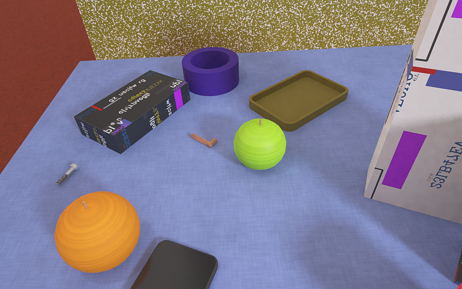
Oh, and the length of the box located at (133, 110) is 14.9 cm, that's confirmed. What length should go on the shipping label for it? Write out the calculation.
True span = 14.9 cm, as given
Answer: 14.9 cm
